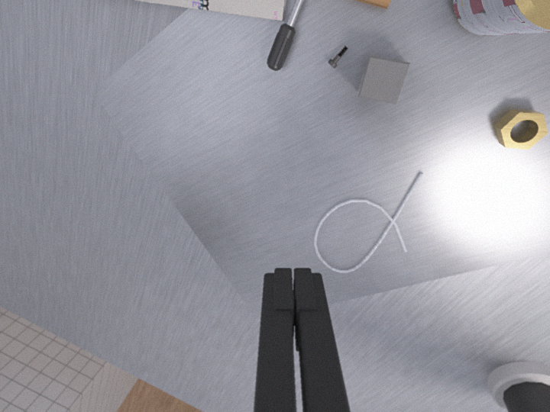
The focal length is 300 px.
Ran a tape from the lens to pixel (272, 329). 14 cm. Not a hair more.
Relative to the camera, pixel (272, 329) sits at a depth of 14 cm.
